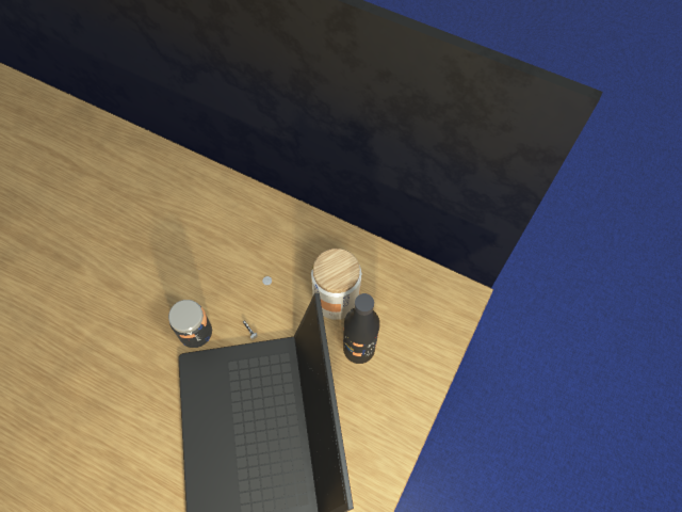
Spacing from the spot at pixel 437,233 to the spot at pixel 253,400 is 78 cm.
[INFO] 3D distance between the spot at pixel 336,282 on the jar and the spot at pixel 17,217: 87 cm
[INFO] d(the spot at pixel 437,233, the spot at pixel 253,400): 78 cm
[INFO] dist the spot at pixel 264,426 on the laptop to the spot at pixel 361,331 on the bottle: 32 cm
